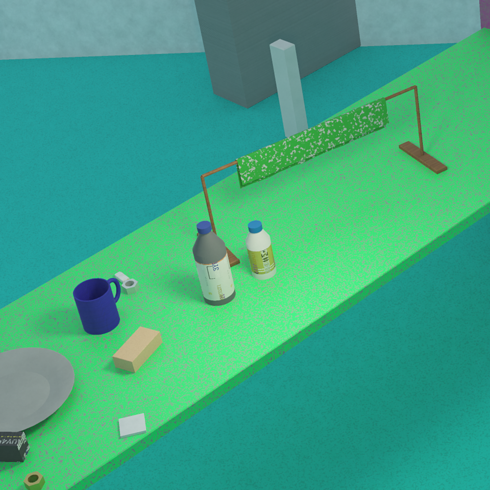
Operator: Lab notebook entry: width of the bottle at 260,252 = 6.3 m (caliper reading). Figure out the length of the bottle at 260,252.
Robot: 0.14 m
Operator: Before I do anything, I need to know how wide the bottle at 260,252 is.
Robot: About 0.05 m, going by the photo. Is 6.3 m a typo?
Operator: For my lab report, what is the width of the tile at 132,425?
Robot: 0.05 m
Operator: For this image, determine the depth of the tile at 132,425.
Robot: 2.32 m
